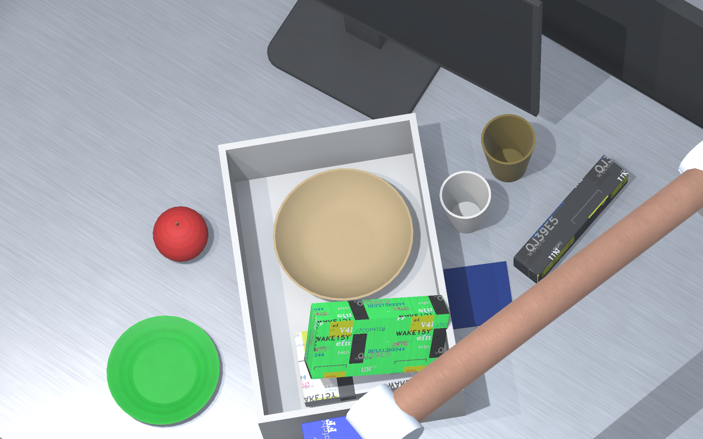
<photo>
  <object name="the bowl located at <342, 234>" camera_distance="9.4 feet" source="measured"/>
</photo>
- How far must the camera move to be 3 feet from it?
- 6.4 feet
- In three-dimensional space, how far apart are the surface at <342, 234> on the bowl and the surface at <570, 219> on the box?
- 0.9 feet
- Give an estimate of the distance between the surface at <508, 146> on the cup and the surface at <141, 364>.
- 1.6 feet
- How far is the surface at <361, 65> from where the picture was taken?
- 9.6 feet
